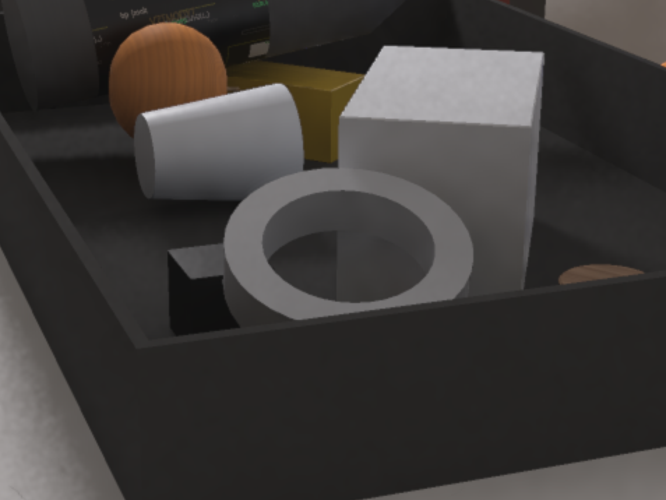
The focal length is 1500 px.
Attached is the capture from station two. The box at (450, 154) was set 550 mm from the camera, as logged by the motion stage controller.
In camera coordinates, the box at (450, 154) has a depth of 550 mm.
